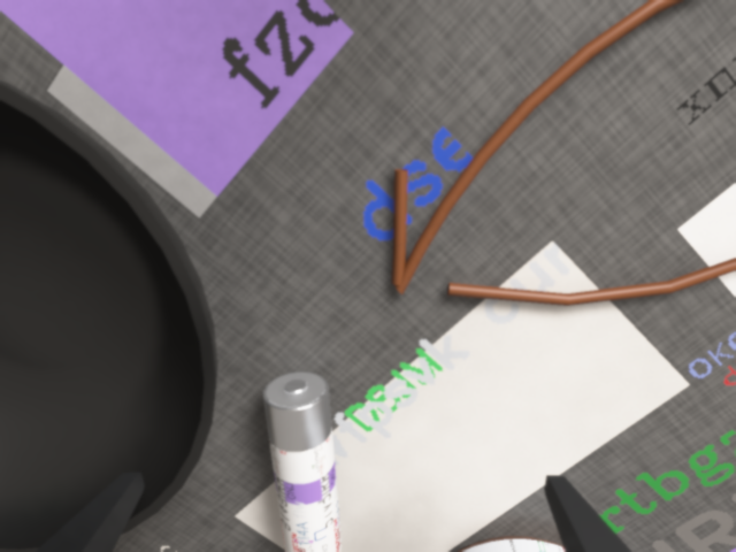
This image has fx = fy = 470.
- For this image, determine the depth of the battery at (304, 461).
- 14.9 cm.
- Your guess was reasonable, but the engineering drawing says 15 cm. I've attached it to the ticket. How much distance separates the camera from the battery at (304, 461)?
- 15 cm.
